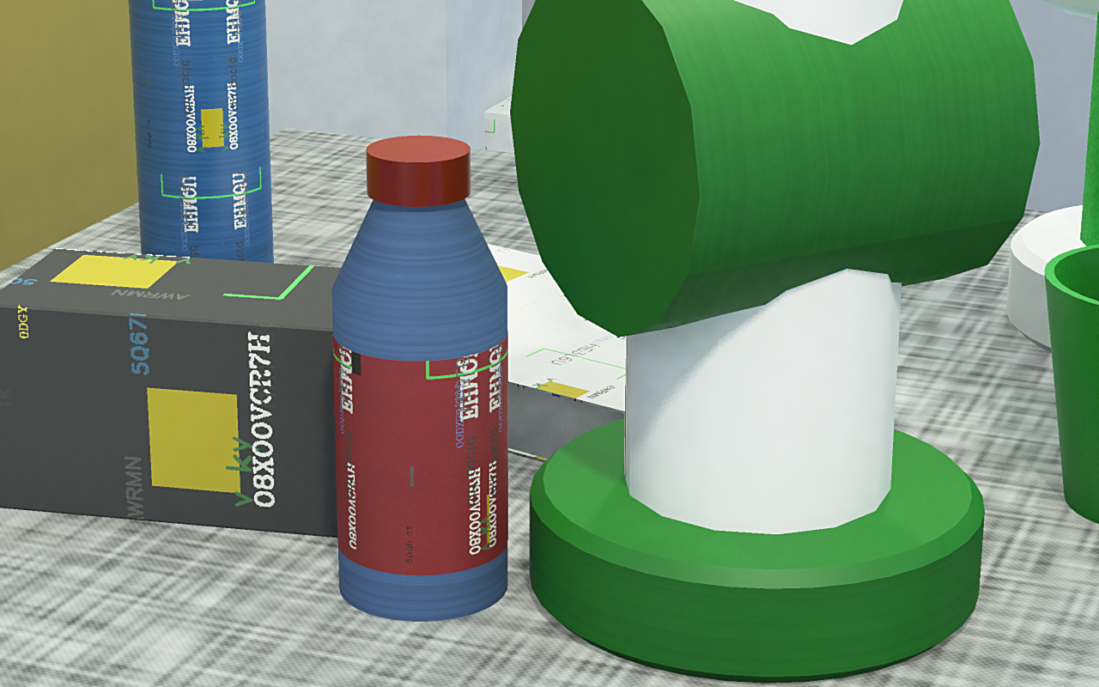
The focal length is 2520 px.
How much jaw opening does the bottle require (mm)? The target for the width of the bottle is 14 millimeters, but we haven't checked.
51 mm or so.
